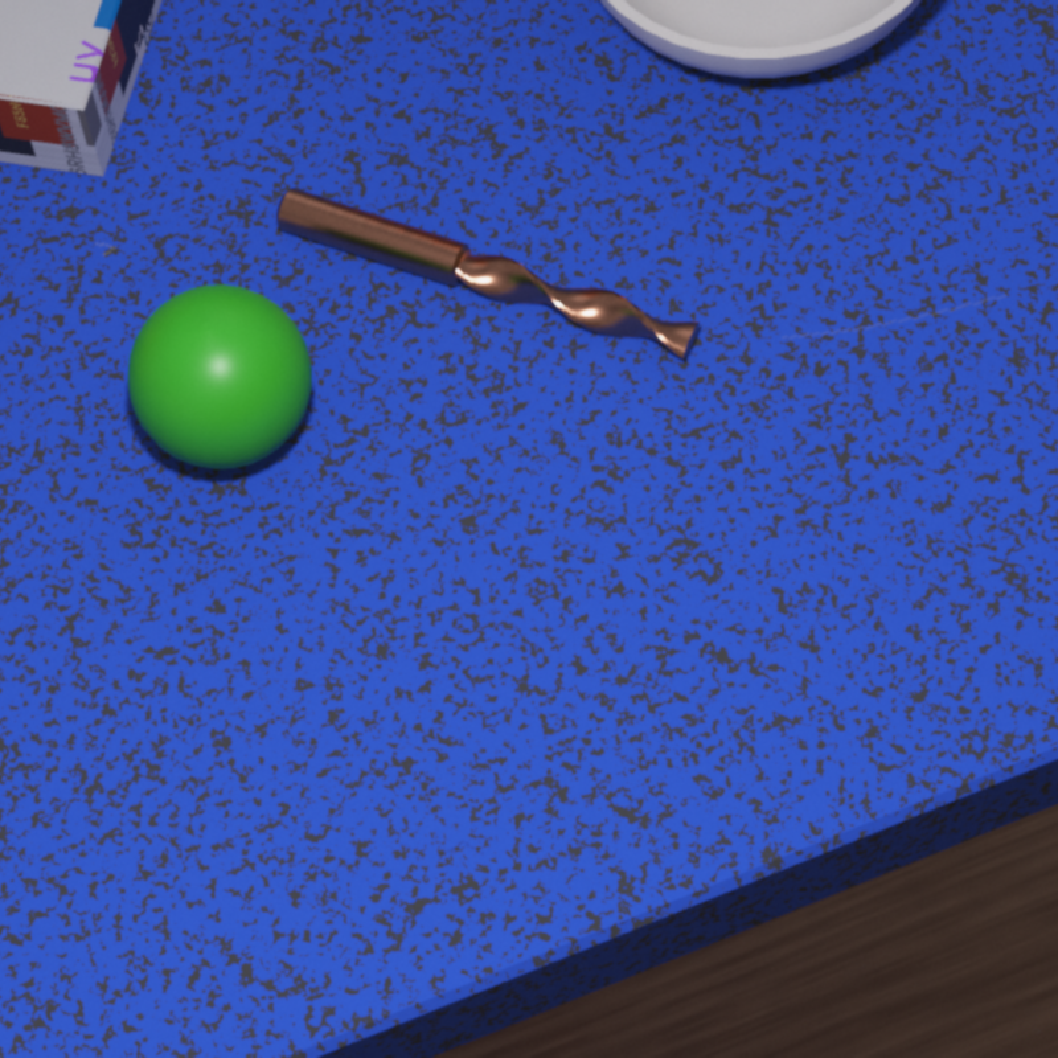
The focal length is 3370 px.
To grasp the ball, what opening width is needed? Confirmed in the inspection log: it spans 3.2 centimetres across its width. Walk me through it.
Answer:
True size = 3.2 cm (as stated)
Answer: 3.2 cm
